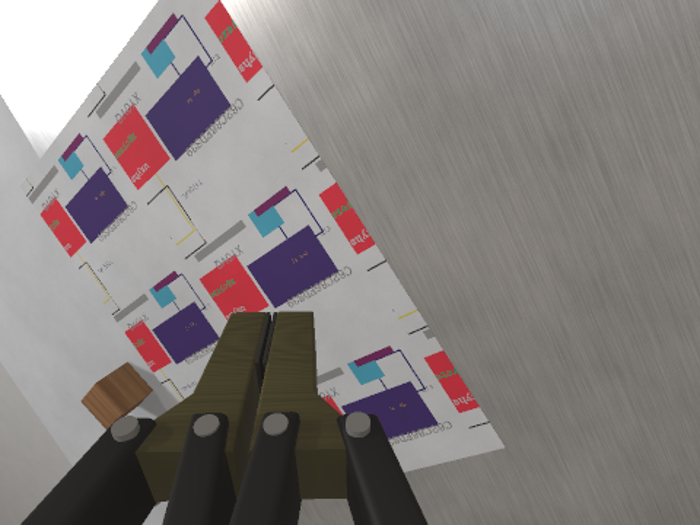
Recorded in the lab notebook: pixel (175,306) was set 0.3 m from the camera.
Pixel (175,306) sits 0.3 m from the camera.
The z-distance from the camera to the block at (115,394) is 0.32 m.
